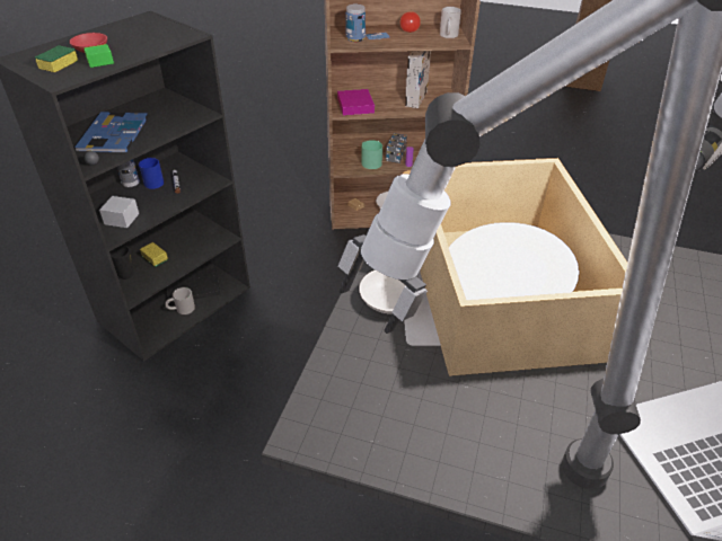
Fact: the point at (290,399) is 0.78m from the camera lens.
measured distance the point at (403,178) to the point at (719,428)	0.539m
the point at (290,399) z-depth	0.78m
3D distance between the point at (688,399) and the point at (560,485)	0.219m
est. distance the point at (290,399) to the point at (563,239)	0.485m
